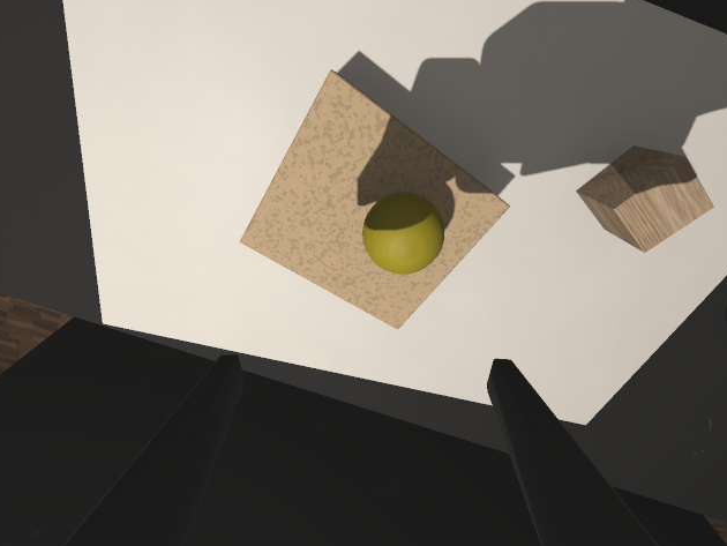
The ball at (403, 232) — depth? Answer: roughly 15.4 centimetres
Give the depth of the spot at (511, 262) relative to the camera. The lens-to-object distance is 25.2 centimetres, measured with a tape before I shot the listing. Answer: 25.2 centimetres
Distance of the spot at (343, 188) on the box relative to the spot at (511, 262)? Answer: roughly 14.6 centimetres
